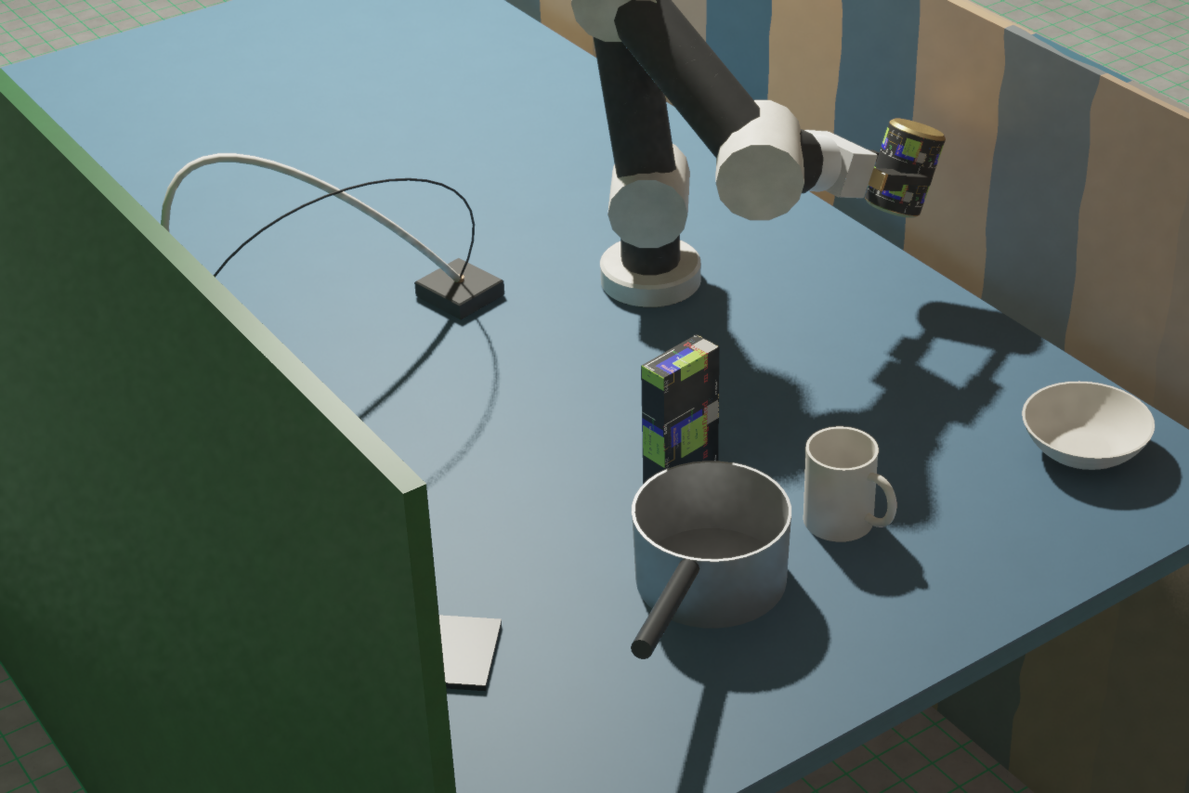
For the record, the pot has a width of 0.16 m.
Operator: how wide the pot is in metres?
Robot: 0.16 m.
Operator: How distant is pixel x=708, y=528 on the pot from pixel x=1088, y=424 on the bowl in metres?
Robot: 0.49 m.
